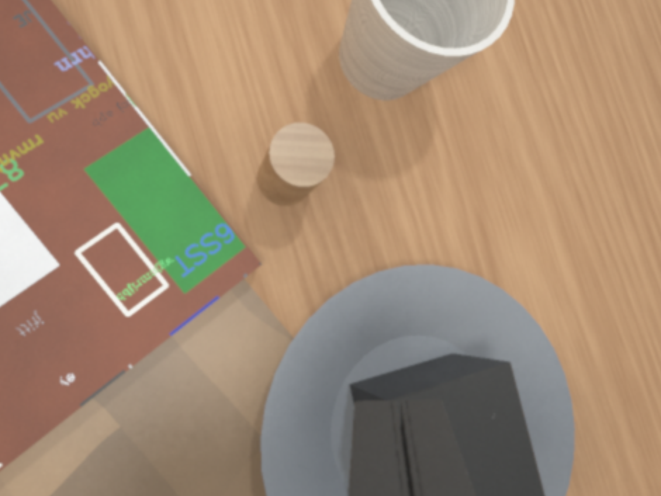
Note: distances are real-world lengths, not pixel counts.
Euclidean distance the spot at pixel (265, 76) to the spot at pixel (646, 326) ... 25.7 cm.
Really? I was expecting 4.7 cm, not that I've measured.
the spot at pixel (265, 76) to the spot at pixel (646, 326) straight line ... 25.7 cm.
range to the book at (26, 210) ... 23 cm.
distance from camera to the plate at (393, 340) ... 27.8 cm.
